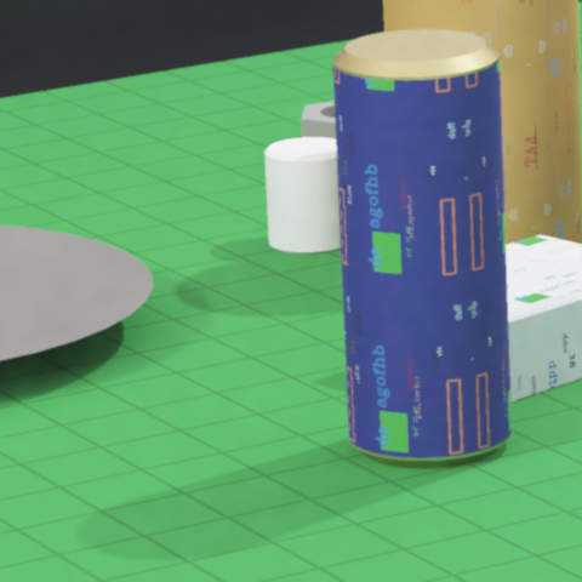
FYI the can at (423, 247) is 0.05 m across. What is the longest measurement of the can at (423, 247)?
0.13 m
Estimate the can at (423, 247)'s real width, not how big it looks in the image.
0.05 m
